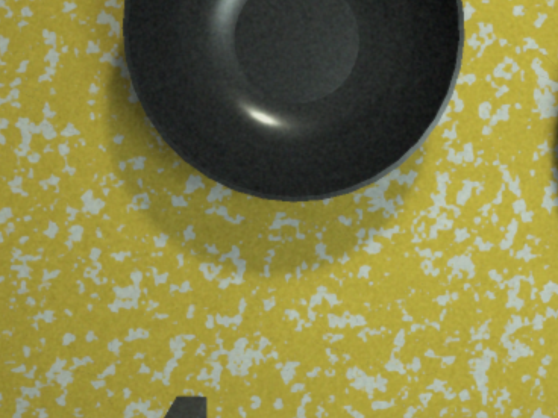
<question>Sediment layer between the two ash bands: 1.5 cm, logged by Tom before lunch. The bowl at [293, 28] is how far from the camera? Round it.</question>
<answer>45 cm</answer>
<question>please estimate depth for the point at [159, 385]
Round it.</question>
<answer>49 cm</answer>
